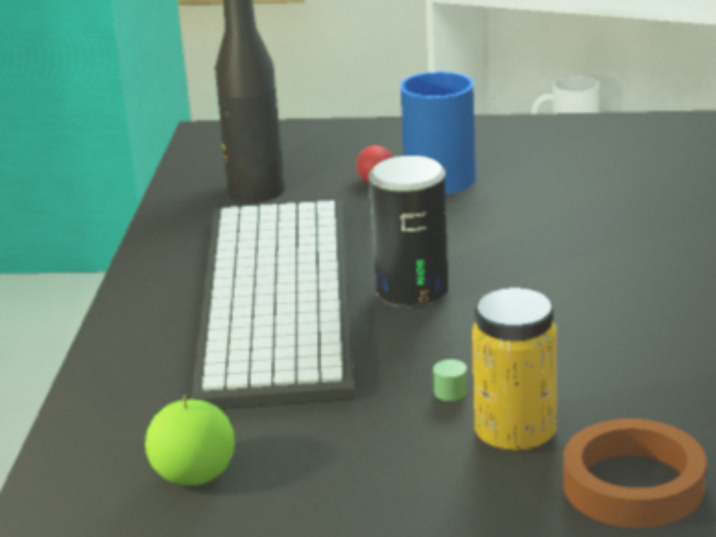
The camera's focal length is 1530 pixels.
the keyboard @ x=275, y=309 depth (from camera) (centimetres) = 134.6
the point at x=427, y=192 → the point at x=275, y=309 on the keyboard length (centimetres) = 16.9
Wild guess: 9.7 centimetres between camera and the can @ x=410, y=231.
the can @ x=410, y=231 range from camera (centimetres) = 132.1
